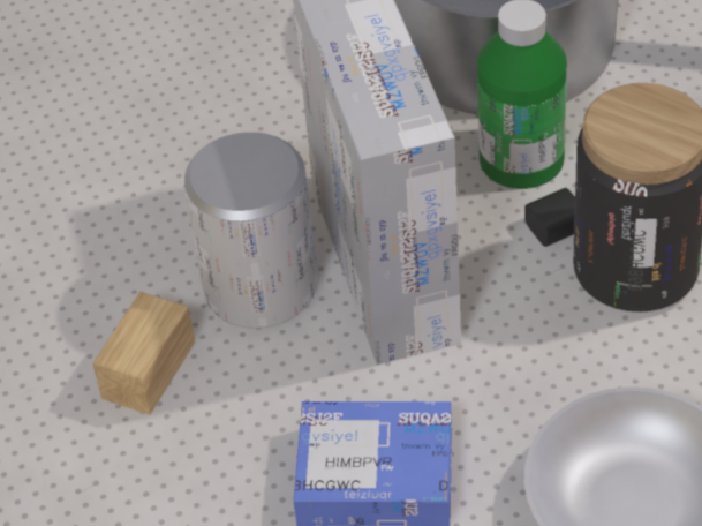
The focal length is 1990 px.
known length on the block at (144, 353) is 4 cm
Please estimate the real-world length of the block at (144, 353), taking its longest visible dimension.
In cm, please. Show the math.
True span ≈ 4.0 cm (your figure)
There's nothing to calculate: the length is 4.0 cm.
